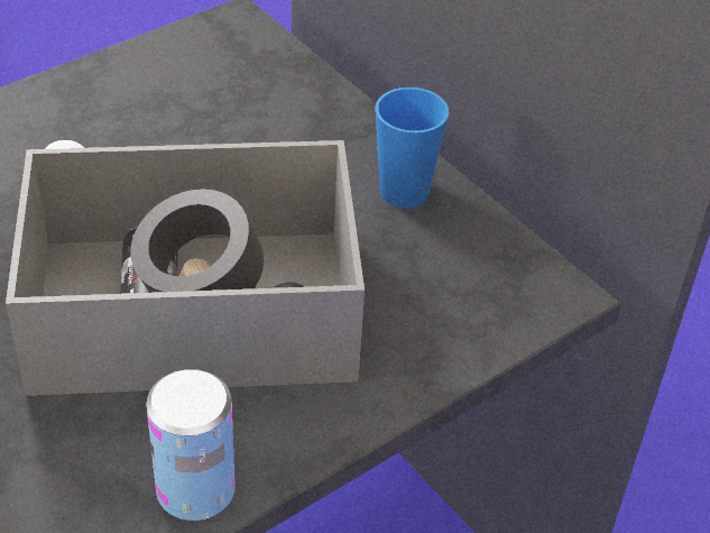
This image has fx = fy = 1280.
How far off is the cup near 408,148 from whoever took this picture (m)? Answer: around 1.27 m
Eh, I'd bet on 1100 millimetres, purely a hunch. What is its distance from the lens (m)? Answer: around 1.27 m
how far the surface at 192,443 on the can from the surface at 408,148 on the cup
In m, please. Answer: around 0.428 m
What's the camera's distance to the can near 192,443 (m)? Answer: around 0.975 m
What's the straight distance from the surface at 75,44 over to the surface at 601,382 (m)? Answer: around 1.641 m
